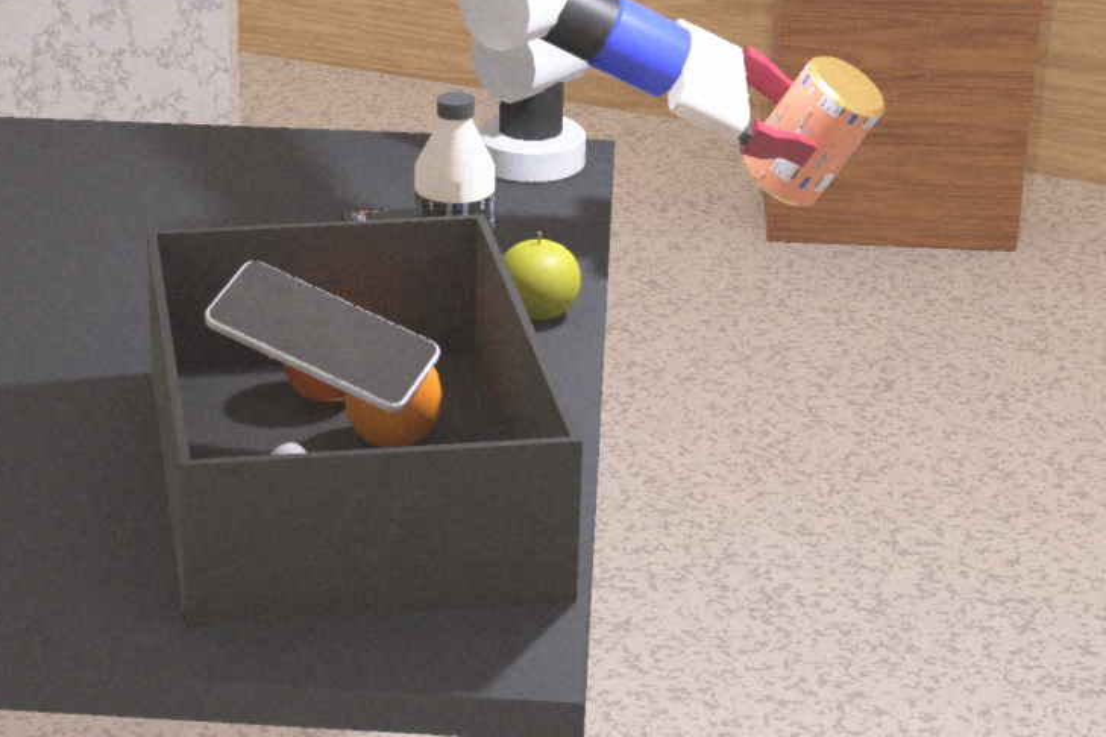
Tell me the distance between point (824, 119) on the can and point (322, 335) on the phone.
about 52 centimetres
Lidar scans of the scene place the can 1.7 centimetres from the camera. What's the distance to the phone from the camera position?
about 197 centimetres
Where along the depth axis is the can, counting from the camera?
About 225 centimetres, going by the photo. Is 1.7 centimetres a typo?
